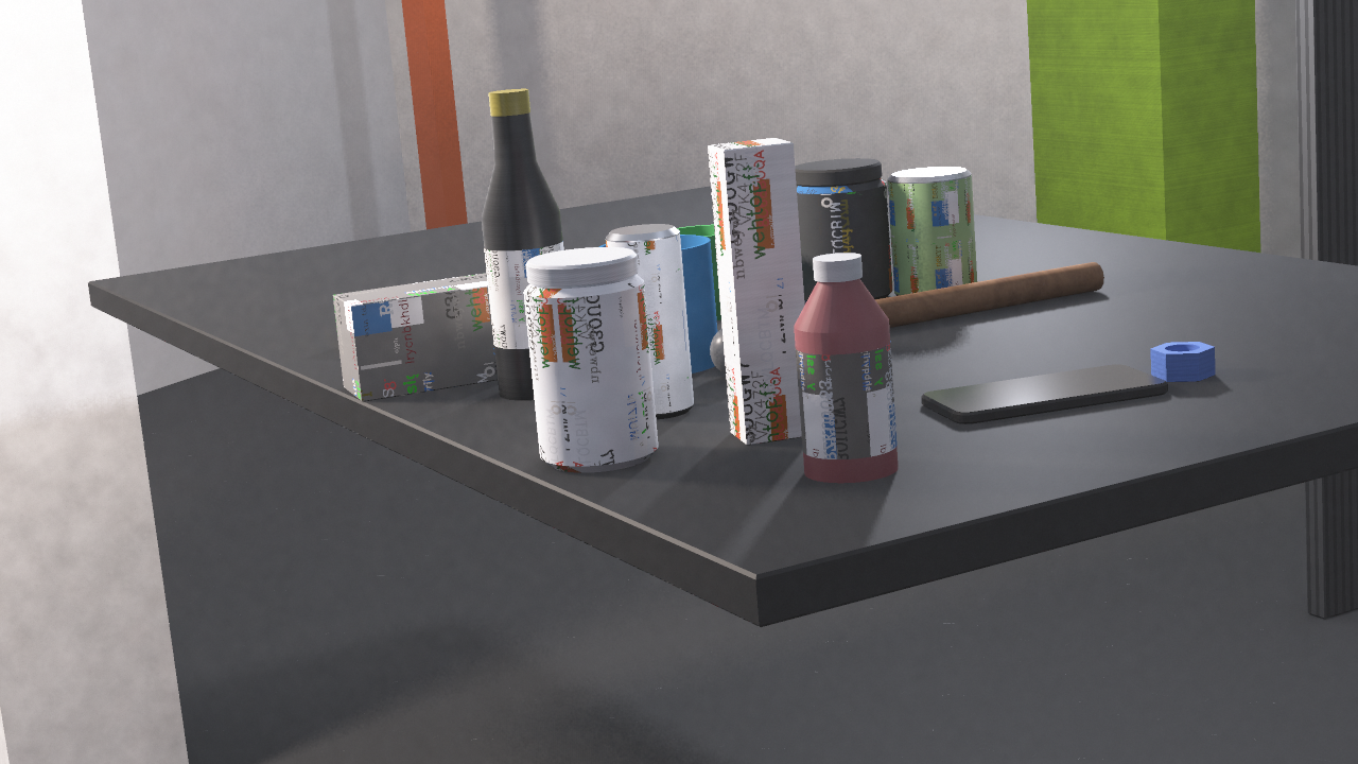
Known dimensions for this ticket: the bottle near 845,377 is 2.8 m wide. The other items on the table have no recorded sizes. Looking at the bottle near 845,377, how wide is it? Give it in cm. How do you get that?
2.8 m can't be right, so I'll go by the picture.
Depth ≈ 130.8 cm
Edge pixels: (796, 371), (892, 364)
Apparent span = √((892 - 796)² + (371 - 364)²) = 96 px
Focal length ≈ 2130 px
Physical span = depth × apparent span / focal length = 130.8 × 96 / 2130 = 5.9 cm
